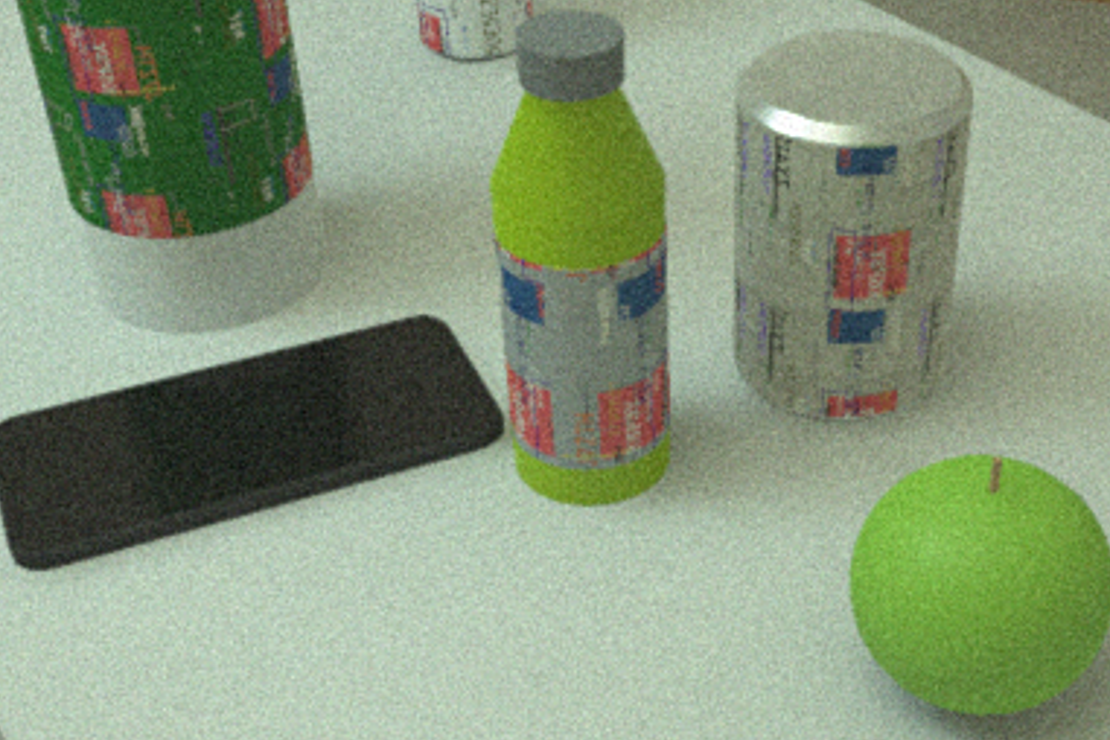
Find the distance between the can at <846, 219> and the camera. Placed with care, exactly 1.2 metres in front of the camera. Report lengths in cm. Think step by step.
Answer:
Depth = 120.0 cm (given)
No estimate is needed, so the answer is 120.0 cm.
